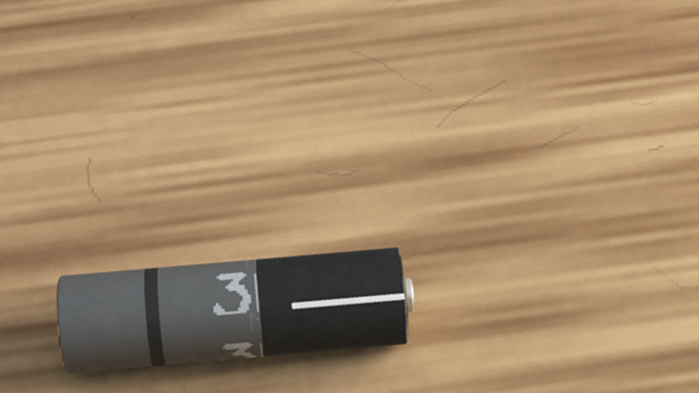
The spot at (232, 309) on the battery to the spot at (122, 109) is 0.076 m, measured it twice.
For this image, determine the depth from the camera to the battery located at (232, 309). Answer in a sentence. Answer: The depth of the battery located at (232, 309) is 0.372 m.
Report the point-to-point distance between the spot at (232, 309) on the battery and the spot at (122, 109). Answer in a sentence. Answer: The distance from the spot at (232, 309) on the battery to the spot at (122, 109) is 0.076 m.
